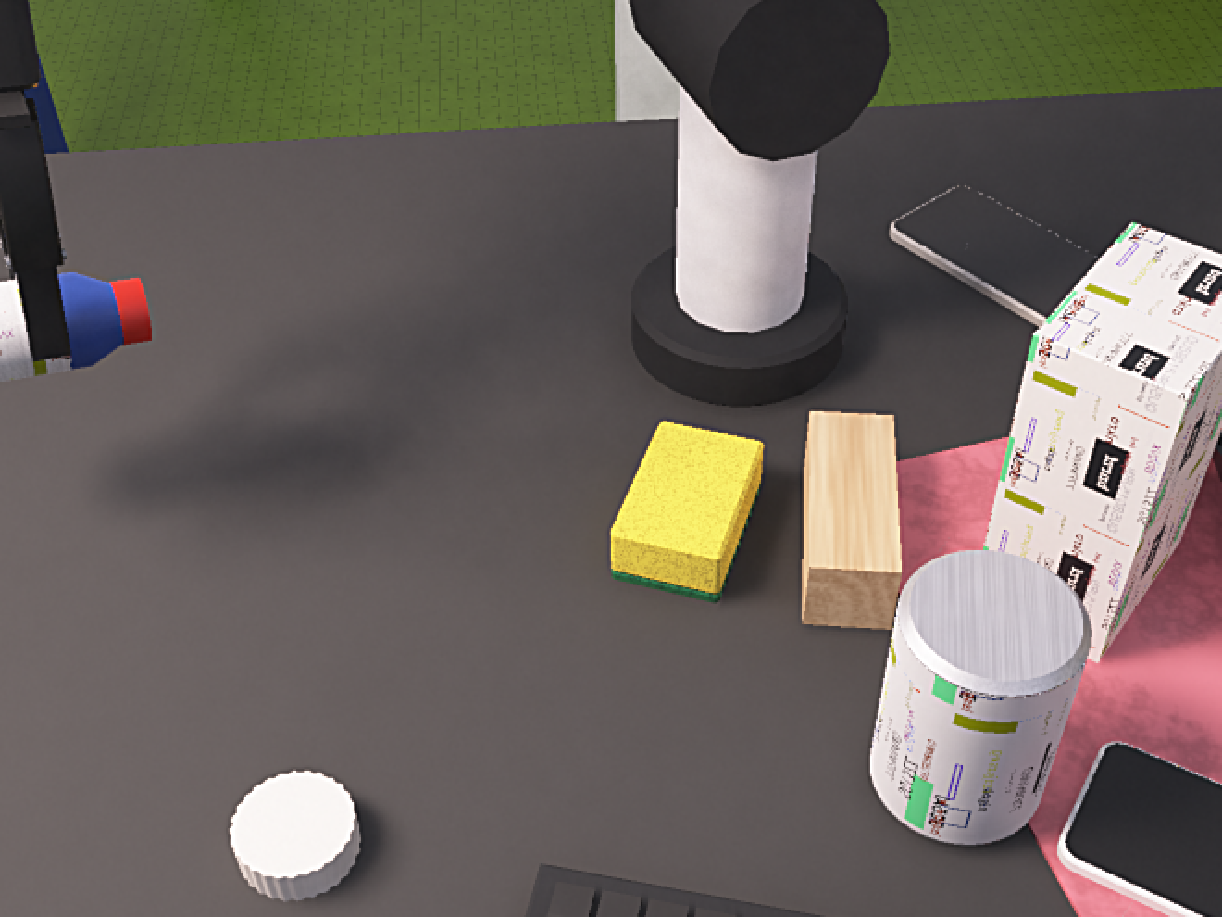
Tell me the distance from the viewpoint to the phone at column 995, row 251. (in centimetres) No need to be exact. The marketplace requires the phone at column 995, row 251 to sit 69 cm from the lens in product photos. About 92 cm from the camera.
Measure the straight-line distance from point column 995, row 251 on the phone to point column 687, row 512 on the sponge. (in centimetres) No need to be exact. ~32 cm
